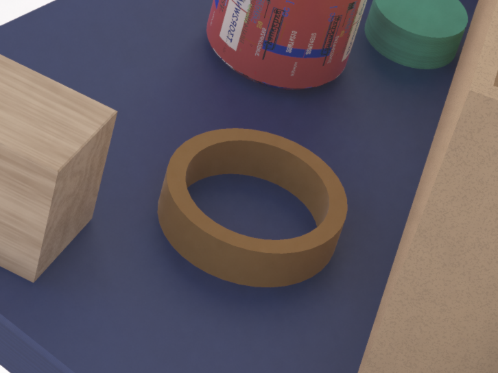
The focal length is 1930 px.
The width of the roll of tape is 93 millimeters.
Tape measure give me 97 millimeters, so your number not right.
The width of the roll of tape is 97 millimeters.
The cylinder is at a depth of 1193 millimeters.
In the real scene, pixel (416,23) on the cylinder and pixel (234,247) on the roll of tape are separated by 255 millimeters, point to point.
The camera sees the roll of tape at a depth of 993 millimeters.
